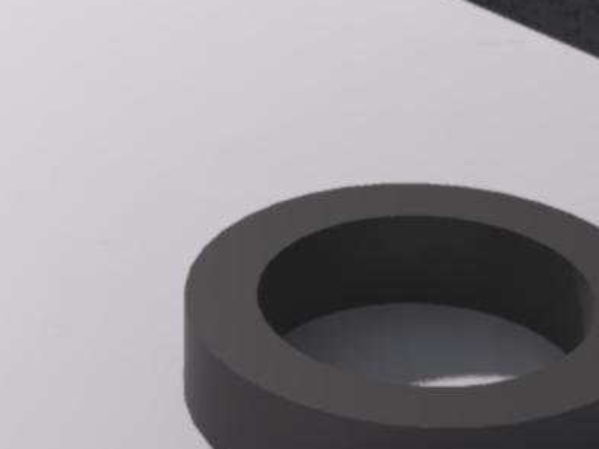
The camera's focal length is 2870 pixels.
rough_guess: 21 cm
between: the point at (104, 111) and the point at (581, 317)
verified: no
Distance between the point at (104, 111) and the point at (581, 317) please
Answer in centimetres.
around 17.2 cm
